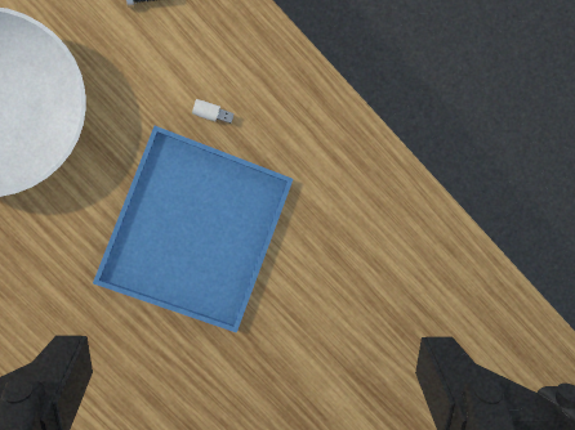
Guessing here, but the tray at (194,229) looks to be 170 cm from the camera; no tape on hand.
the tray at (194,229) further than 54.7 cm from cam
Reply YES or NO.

NO

